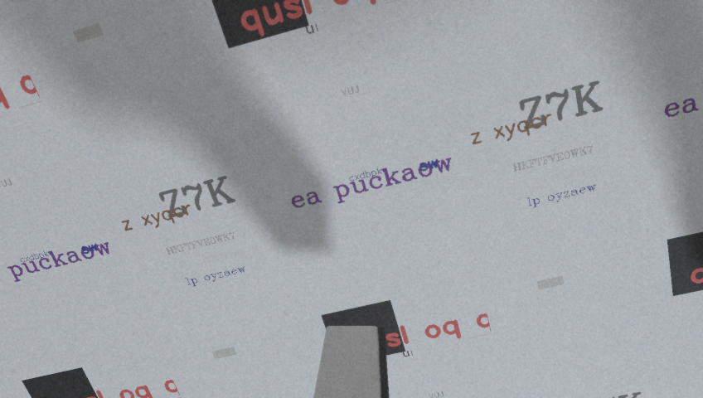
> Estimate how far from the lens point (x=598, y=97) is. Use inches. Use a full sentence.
Point (x=598, y=97) is at a depth of 4.6 in.
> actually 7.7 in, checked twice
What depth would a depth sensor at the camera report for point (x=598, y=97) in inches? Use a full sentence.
The camera sees point (x=598, y=97) at a depth of 7.7 in.
